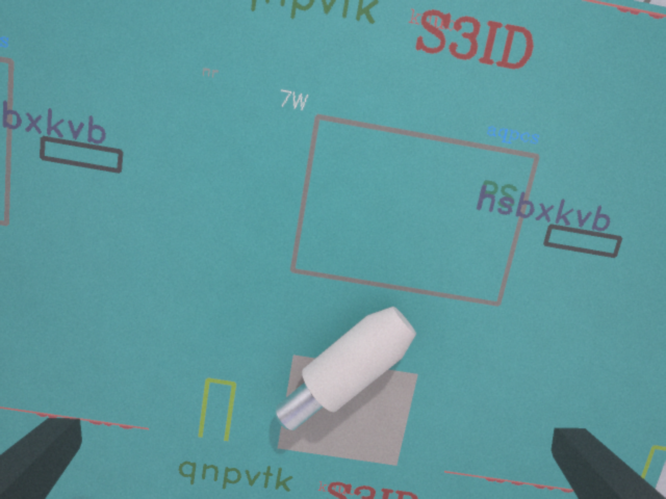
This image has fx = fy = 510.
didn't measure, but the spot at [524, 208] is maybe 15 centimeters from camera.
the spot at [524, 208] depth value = 13.6 centimeters
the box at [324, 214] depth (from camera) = 13.6 centimeters
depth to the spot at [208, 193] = 13.4 centimeters
